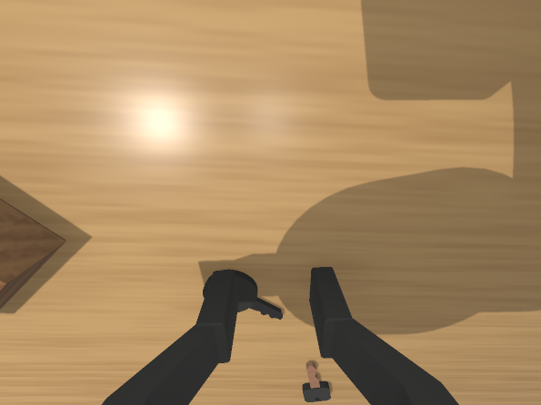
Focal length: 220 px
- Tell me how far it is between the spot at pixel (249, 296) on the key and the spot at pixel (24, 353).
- Approx. 14.1 centimetres.
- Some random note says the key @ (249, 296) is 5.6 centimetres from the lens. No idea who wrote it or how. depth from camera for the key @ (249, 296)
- Approx. 10.3 centimetres.
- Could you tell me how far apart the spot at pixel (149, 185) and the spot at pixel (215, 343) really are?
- Approx. 6.1 centimetres.
